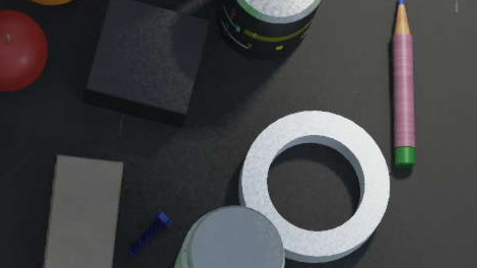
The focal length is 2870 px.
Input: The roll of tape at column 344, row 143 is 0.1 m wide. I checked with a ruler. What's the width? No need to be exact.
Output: 0.1 m wide.
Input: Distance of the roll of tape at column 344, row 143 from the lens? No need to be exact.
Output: The depth is 2.2 m.
